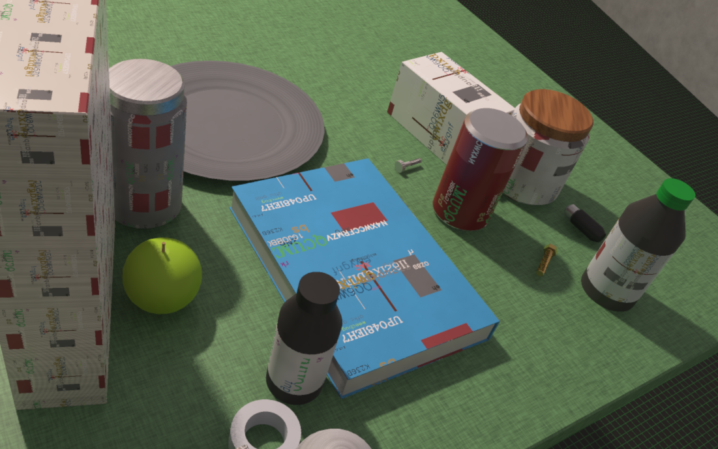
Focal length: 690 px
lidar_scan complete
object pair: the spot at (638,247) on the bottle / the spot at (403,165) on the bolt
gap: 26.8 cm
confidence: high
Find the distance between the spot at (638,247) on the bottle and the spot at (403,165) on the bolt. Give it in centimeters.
26.8 cm
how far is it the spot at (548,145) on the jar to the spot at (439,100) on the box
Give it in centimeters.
13.9 cm
